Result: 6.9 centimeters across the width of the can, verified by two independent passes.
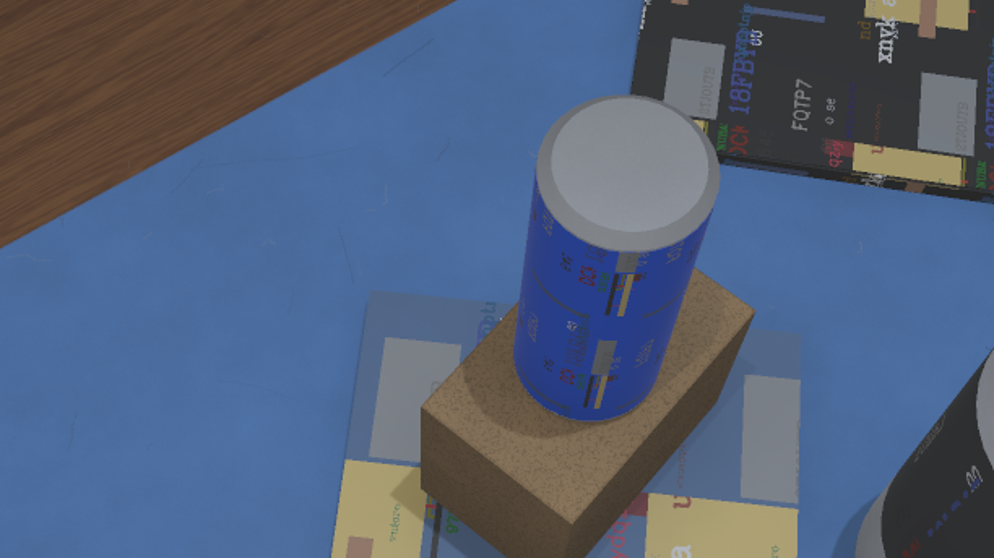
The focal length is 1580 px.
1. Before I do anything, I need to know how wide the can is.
6.9 centimeters
